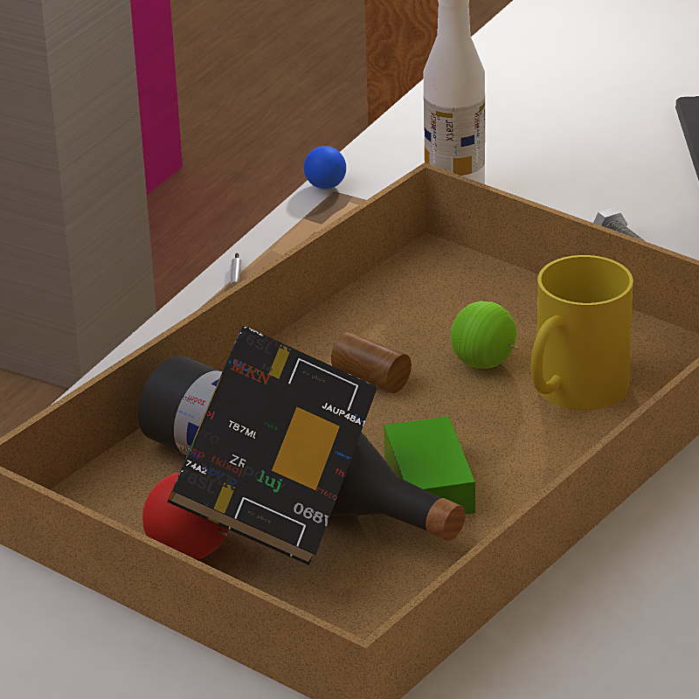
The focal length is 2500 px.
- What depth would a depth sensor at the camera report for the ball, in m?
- 2.48 m
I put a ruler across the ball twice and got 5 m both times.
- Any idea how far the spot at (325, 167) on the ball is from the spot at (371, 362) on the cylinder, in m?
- 0.36 m
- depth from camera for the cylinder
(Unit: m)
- 2.19 m
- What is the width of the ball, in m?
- 5 m can't be right. It looks like about 0.04 m.
